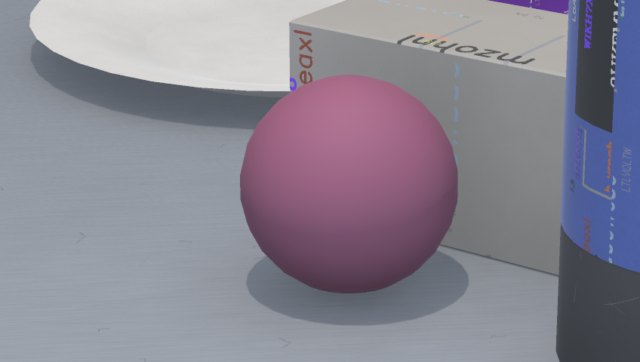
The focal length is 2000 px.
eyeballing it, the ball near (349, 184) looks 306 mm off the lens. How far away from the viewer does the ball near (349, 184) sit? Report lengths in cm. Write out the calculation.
True size ≈ 6.5 cm
Endpoints: (240, 184), (457, 184)
Apparent size = 457 - 240 = 217 px
Depth = focal length · true size / apparent size = 2000 · 6.5 / 217 = 59.9 cm
